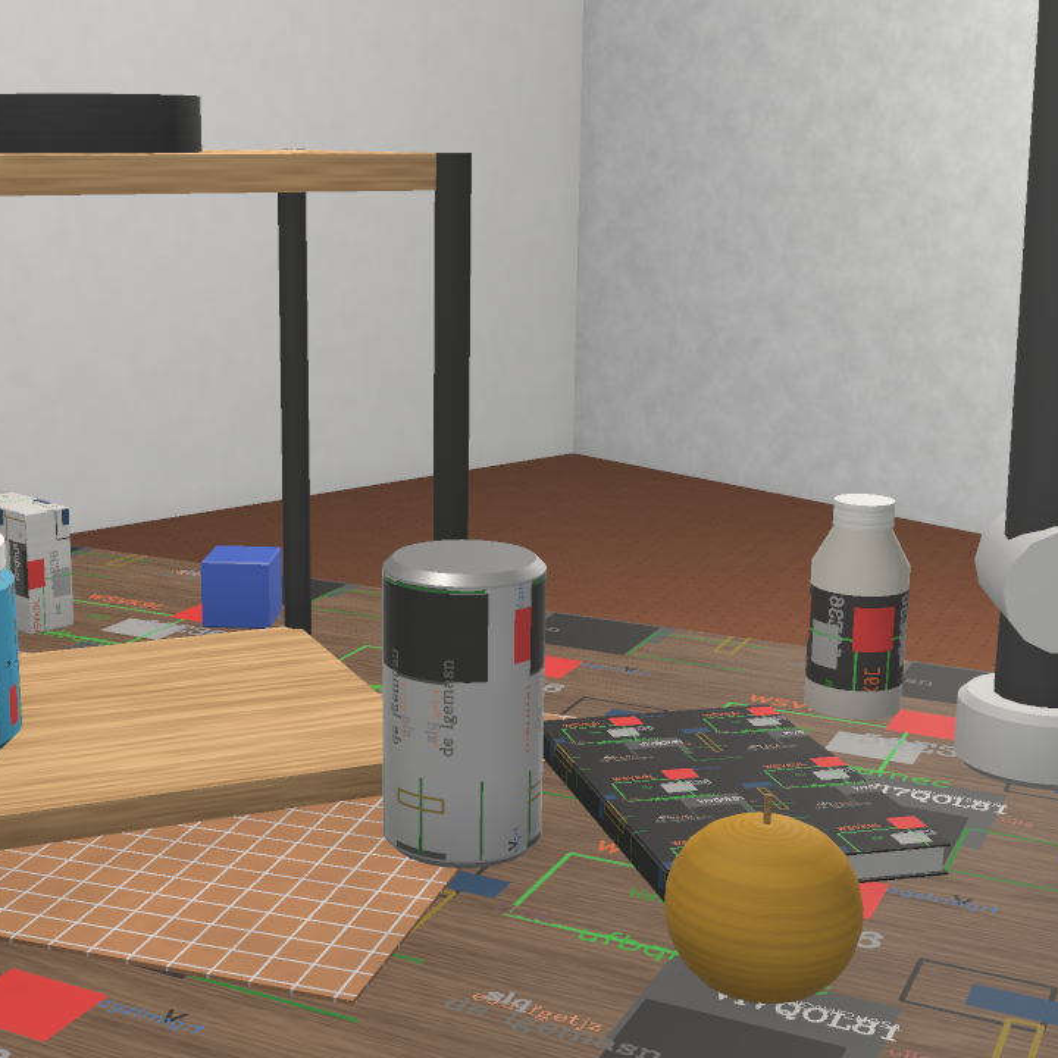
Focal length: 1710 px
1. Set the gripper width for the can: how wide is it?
Close to 2.5 in.
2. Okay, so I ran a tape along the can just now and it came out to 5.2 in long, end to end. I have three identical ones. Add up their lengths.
That comes to 15.6 in.
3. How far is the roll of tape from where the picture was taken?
Depth: 27.6 in.
